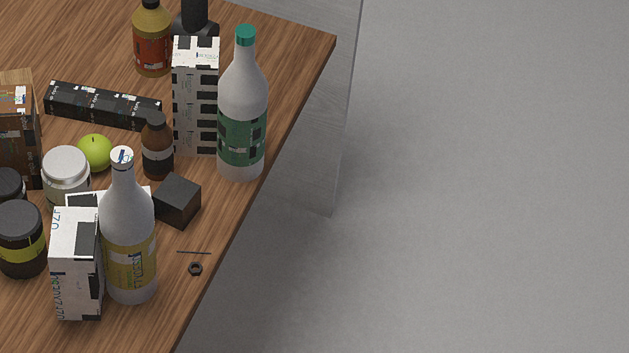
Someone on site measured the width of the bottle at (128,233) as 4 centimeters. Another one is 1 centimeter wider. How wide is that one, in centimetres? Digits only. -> 5
